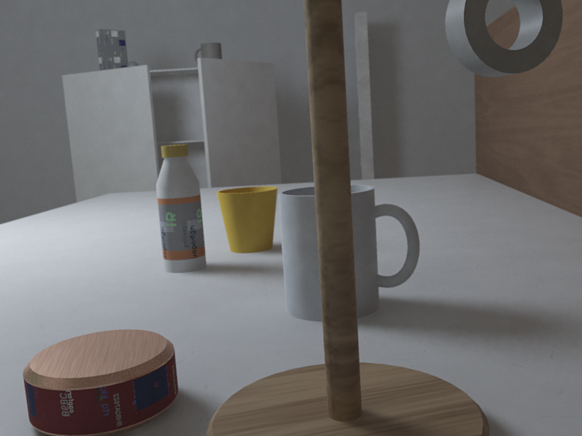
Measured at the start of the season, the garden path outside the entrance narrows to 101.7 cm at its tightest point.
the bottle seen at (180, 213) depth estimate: 69.2 cm
